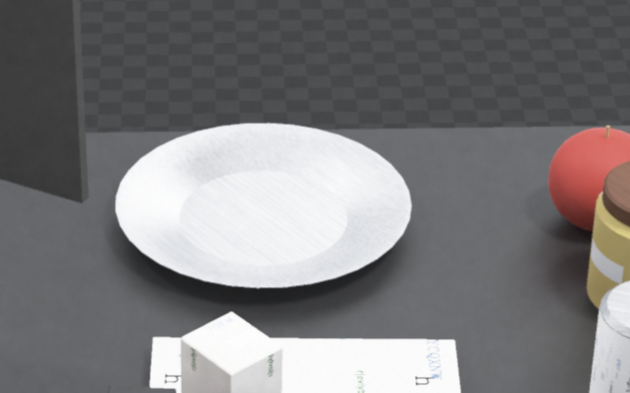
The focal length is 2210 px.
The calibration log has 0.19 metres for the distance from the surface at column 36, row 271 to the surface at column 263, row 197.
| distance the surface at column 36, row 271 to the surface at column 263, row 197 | 0.19 metres |
